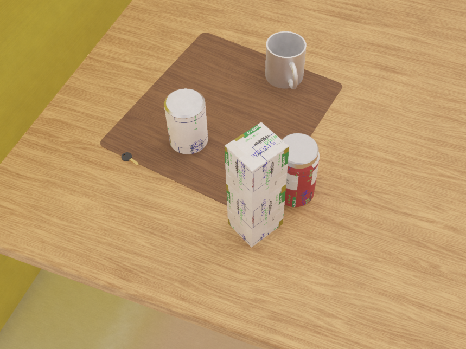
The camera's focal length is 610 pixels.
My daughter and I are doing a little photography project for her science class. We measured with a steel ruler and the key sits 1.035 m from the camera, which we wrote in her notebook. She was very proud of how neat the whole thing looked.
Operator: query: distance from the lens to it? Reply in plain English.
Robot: Along the camera's viewing axis, the key is 1.035 m out.
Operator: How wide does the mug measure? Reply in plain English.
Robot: The width of the mug is 0.07 m.
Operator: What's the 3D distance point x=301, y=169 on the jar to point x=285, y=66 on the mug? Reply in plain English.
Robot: The segment joining point x=301, y=169 on the jar and point x=285, y=66 on the mug has a length of 0.271 m.
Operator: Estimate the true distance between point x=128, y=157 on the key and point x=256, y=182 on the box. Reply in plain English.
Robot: The direct distance between point x=128, y=157 on the key and point x=256, y=182 on the box works out to 0.314 m.
